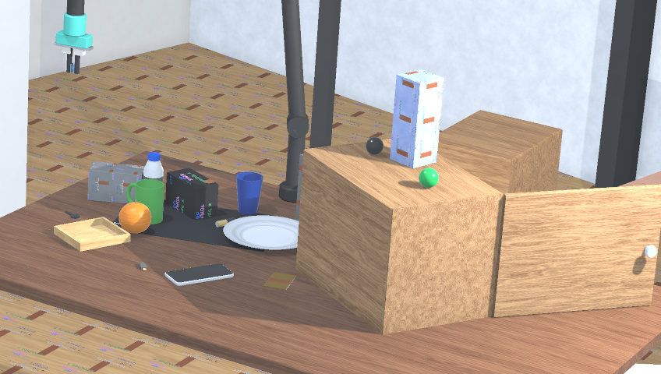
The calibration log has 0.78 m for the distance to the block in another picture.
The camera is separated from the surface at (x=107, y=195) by 5.4 m.
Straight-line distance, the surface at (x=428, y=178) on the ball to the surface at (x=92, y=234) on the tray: 0.9 m.
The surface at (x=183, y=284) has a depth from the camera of 5 m.
